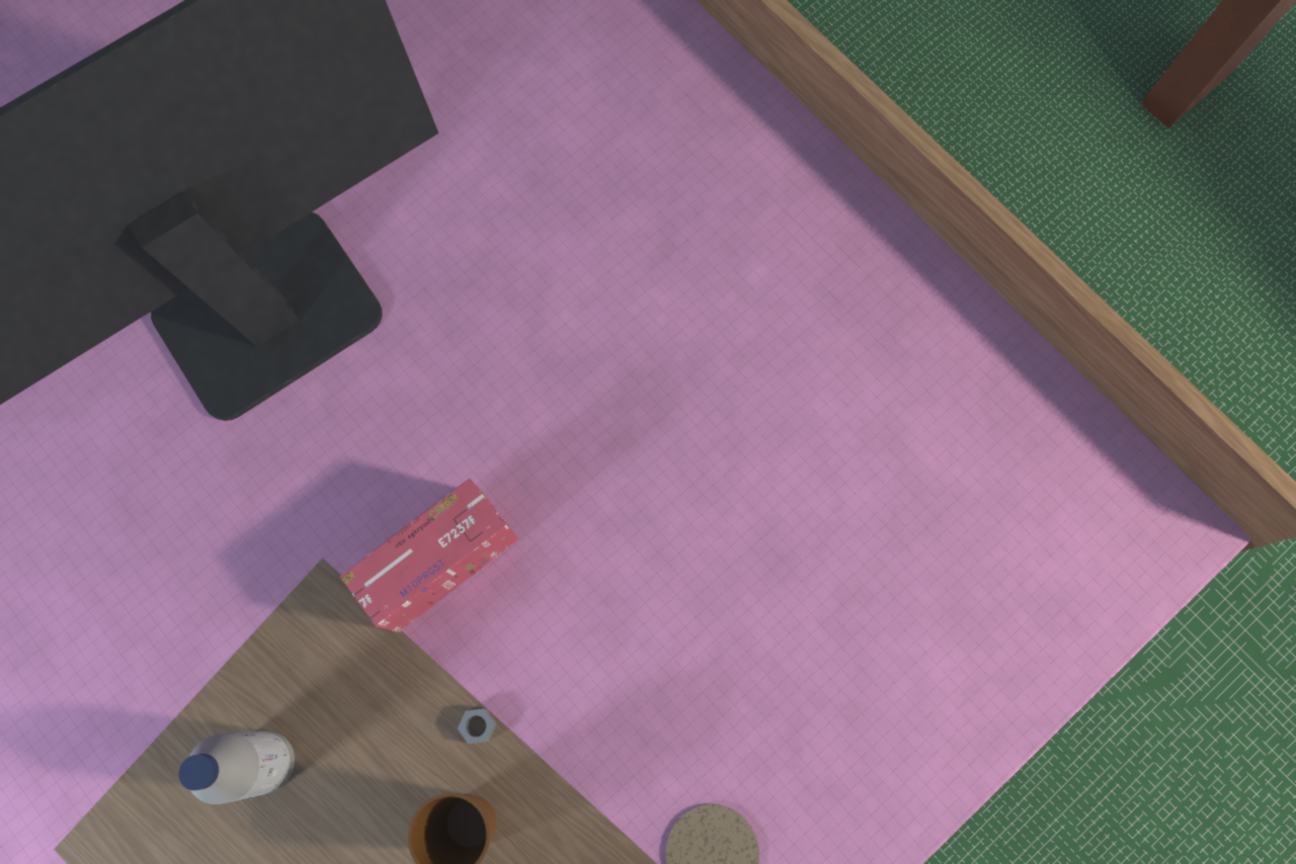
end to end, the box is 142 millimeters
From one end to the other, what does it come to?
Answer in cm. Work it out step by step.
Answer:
Physical span ≈ 14.2 cm (given)
No estimate is needed, so the answer is 14.2 cm.
